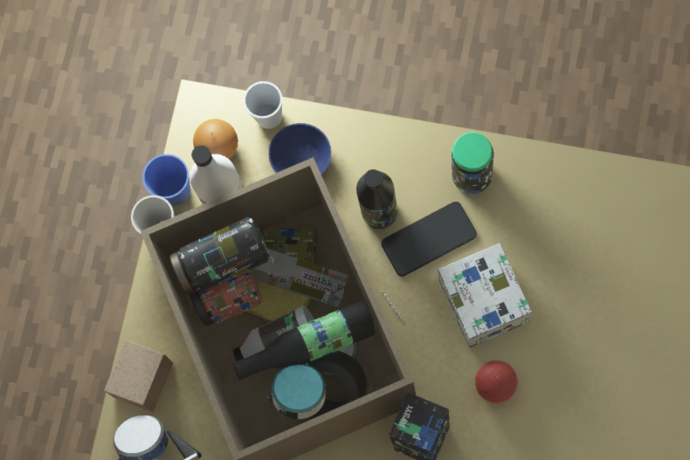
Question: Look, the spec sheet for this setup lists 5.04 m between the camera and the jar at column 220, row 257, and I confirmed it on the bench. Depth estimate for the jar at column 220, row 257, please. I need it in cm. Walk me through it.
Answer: Depth = 504.0 cm (from the question)
Answer: 504.0 cm
